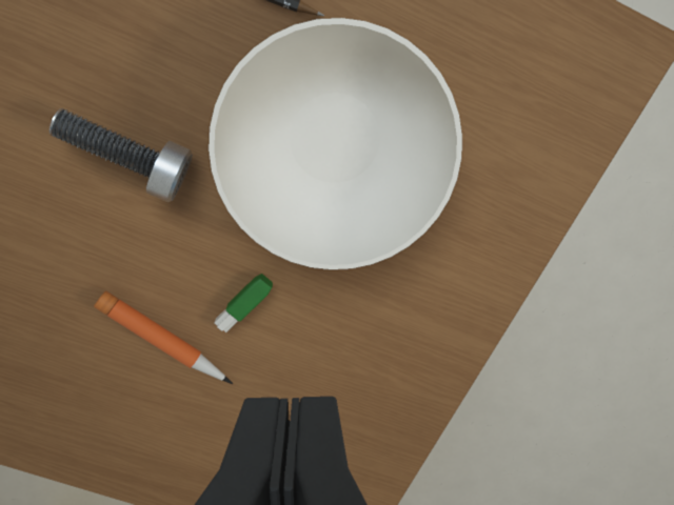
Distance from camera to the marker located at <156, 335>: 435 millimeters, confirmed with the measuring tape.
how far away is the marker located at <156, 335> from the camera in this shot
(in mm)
435 millimeters
